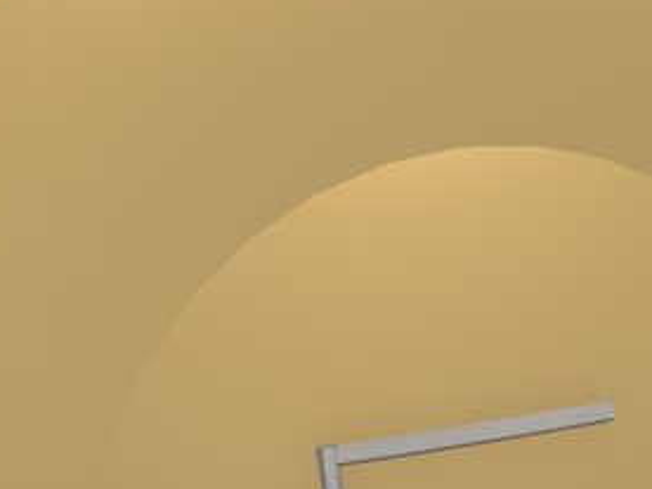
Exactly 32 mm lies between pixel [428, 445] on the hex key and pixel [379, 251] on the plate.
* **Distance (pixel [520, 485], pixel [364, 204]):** 54 mm
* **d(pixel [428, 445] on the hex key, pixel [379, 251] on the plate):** 32 mm
